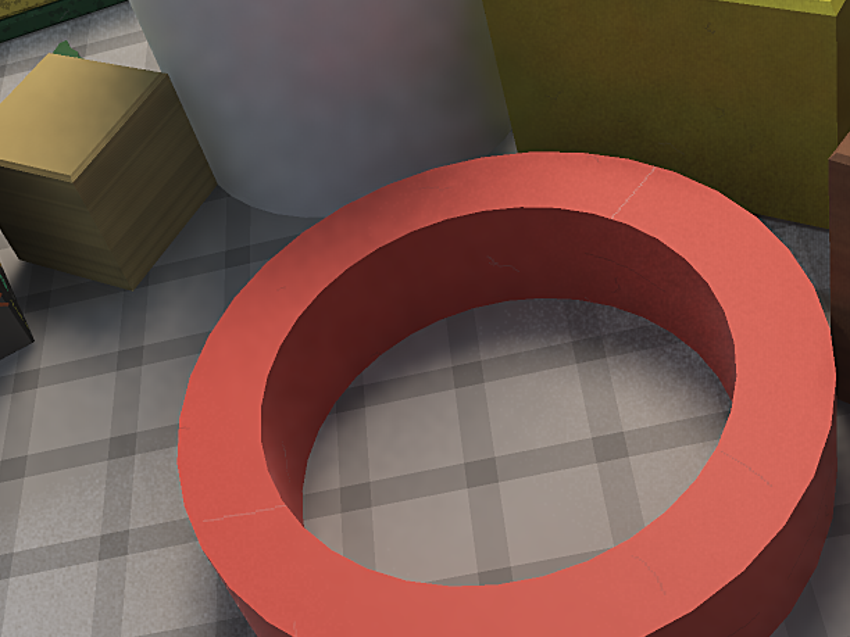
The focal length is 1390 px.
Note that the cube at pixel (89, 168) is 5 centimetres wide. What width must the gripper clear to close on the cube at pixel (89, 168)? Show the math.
Physical span ≈ 5.0 cm (from the question)
There's nothing to calculate: the width is 5.0 cm.
